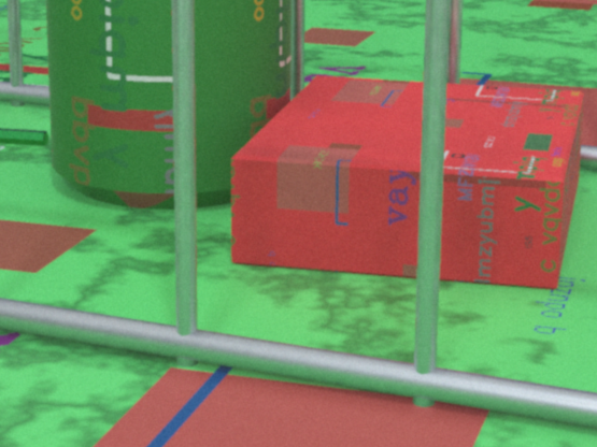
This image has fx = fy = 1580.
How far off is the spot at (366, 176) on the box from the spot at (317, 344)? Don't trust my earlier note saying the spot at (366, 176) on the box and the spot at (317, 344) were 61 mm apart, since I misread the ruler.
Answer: 49 mm
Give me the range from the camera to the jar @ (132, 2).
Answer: 389 mm
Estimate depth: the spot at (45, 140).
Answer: 470 mm
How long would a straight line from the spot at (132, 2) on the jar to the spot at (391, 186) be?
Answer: 84 mm
